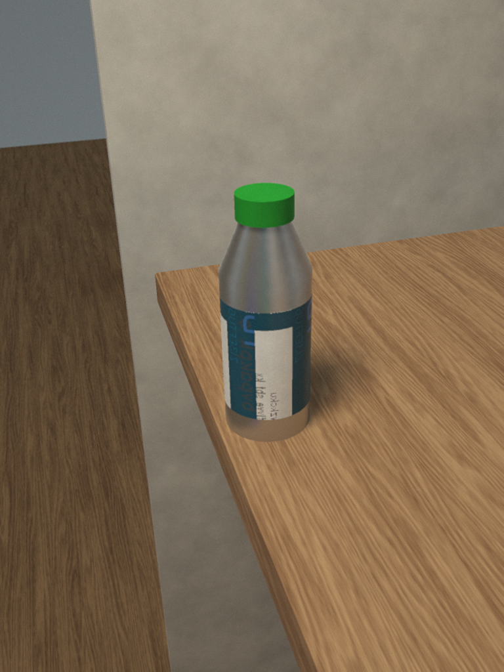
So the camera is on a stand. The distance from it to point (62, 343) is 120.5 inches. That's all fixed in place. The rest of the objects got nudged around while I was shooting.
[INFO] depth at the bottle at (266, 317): 18.8 inches
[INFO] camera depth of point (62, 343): 120.5 inches
